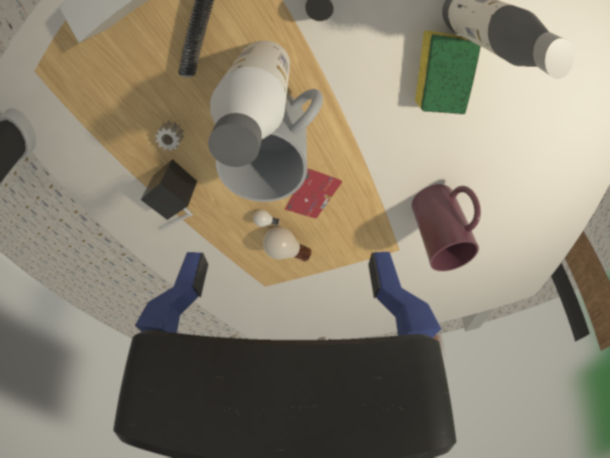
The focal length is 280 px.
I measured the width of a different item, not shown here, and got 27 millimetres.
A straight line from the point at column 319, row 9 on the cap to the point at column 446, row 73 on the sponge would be 139 millimetres long.
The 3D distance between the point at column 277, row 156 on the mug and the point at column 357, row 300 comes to 472 millimetres.
